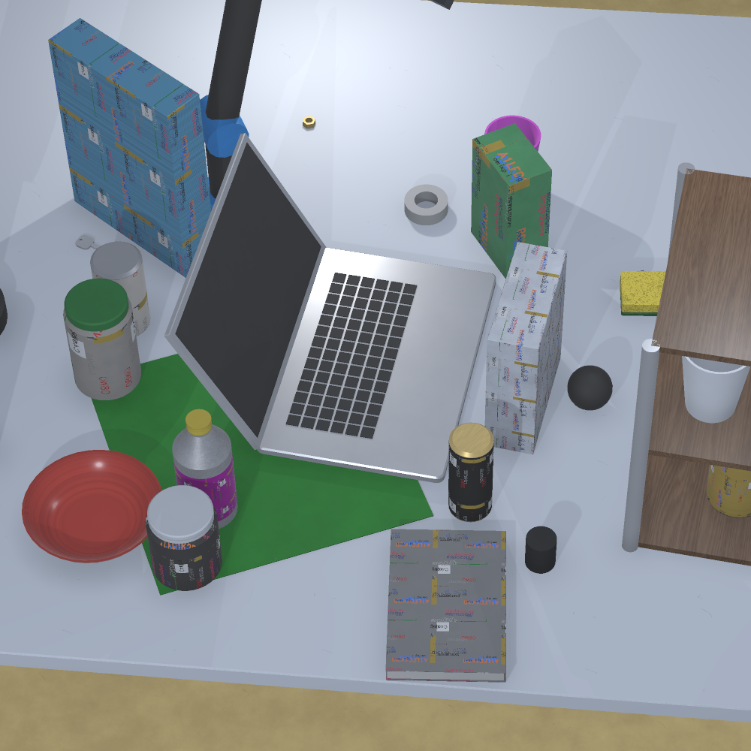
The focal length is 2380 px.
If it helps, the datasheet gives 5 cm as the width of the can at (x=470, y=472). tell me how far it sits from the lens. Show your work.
True size = 5.0 cm (from the question)
Endpoints: (448, 471), (492, 473)
Size in the image = sqrt((492 - 448)^2 + (473 - 471)^2) = 44 px
Depth = focal length * true size / size in the image = 2380 * 5.0 / 44 = 270.5 cm
